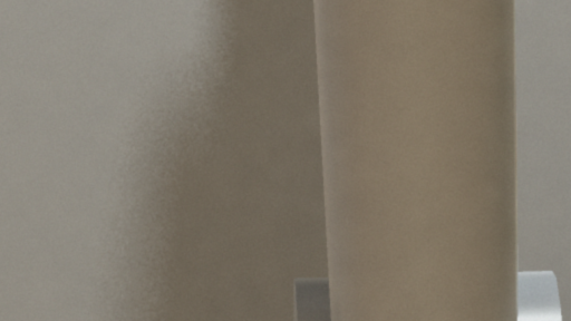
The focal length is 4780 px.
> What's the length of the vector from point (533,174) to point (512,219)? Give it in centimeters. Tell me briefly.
Looks like 15.9 cm.
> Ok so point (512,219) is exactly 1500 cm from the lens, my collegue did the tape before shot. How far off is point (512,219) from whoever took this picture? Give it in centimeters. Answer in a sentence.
About 103.7 cm, going by the photo. Is 1500 cm a typo?
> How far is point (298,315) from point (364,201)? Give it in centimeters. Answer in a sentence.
It's about 6.5 cm.
